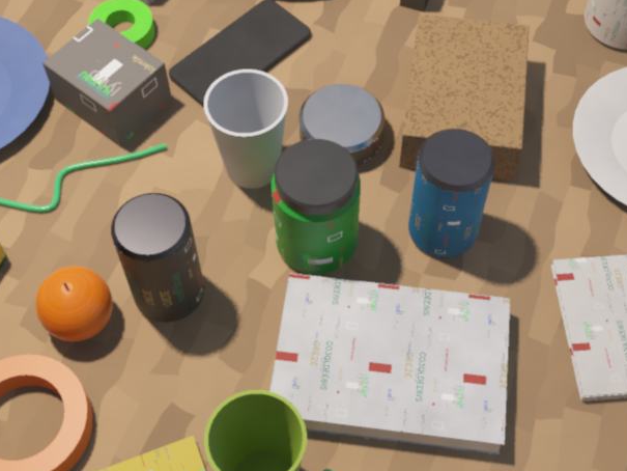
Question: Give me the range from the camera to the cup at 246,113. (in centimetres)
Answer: Approximately 98.3 centimeters

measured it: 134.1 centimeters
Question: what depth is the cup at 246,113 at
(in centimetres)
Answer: 134.1 centimeters

